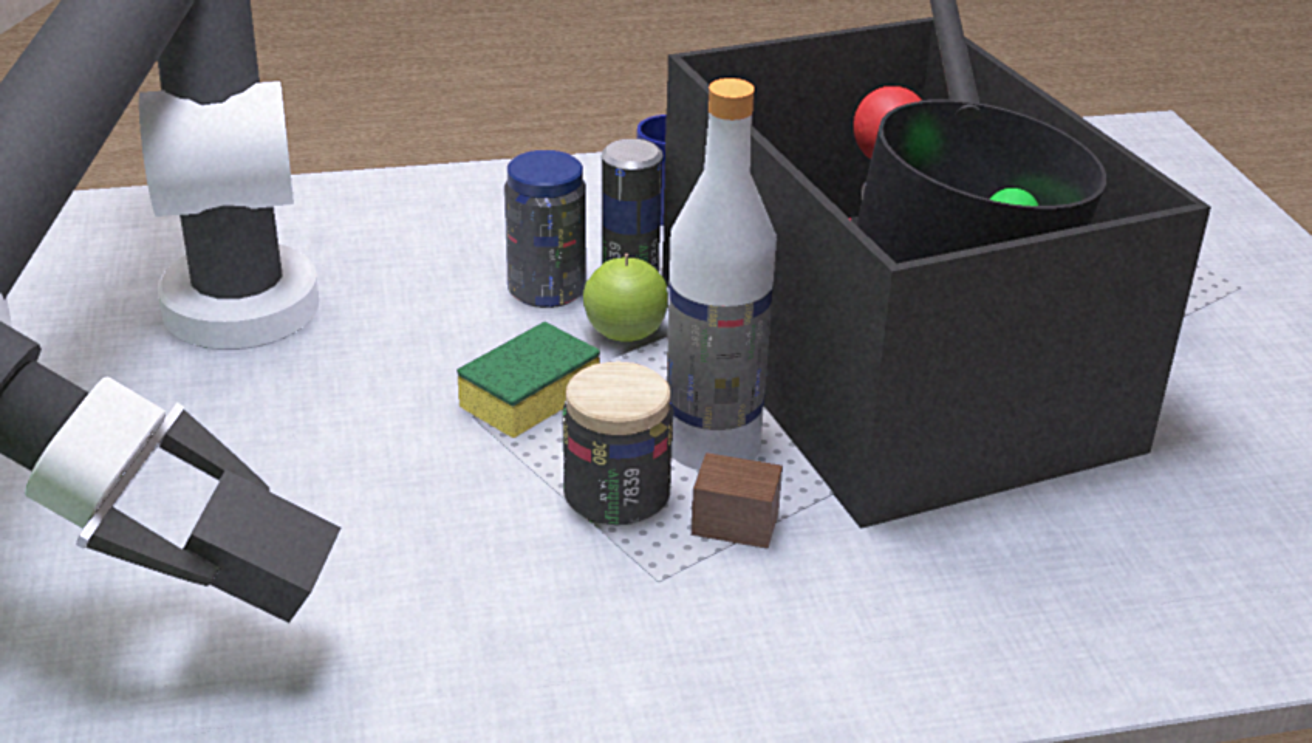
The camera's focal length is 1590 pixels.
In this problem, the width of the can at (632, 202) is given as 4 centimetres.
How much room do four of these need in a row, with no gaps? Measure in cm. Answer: 16
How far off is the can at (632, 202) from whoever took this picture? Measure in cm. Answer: 110
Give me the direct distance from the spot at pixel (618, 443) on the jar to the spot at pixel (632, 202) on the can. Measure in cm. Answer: 26
